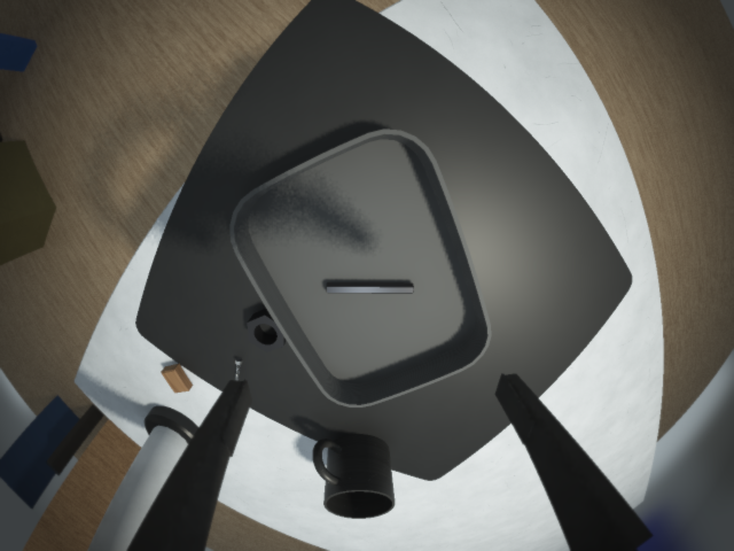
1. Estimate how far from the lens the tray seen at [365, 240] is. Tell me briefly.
Depth: 22.7 cm.
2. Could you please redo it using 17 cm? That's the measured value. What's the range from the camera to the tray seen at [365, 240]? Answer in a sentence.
The depth is 17 cm.
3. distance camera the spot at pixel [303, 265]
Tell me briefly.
17.4 cm from the camera.
